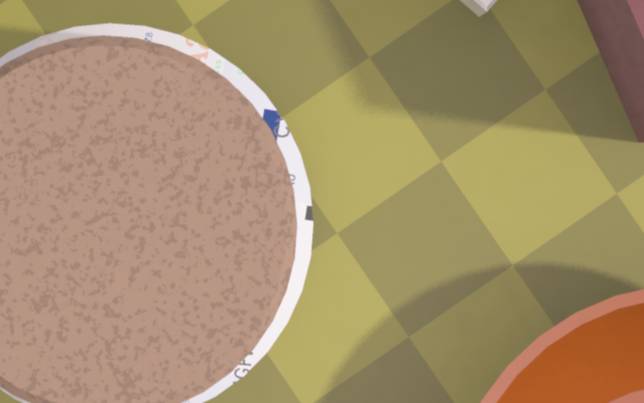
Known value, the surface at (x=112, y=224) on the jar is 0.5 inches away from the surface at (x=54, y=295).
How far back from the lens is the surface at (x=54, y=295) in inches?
13
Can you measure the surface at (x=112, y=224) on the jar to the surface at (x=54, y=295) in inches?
0.5
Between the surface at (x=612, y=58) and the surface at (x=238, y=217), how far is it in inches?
4.3
